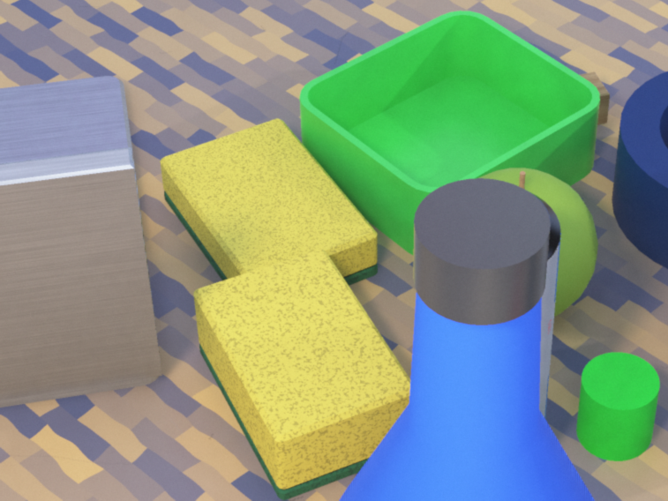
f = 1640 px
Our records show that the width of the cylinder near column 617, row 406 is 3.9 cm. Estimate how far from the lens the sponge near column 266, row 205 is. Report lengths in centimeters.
95.4 cm
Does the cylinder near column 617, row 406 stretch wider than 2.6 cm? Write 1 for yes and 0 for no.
1
